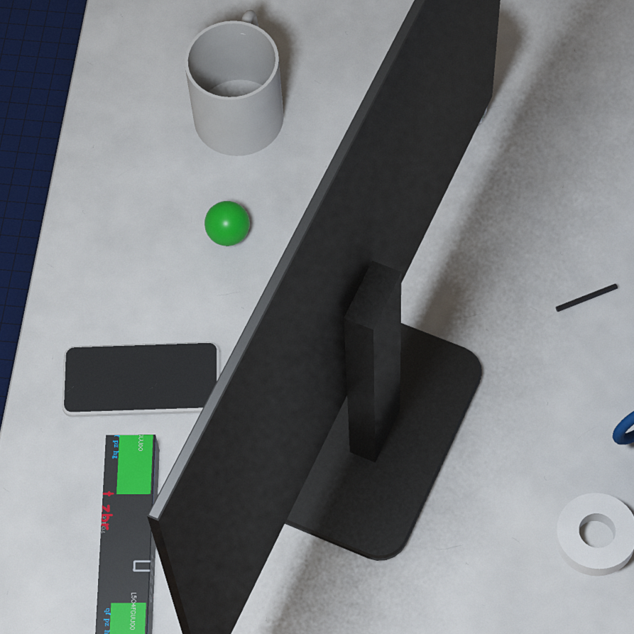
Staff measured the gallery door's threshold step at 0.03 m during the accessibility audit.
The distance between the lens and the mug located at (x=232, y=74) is 1.99 m.
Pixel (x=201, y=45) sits 1.92 m from the camera.
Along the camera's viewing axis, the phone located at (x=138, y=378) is 1.85 m out.
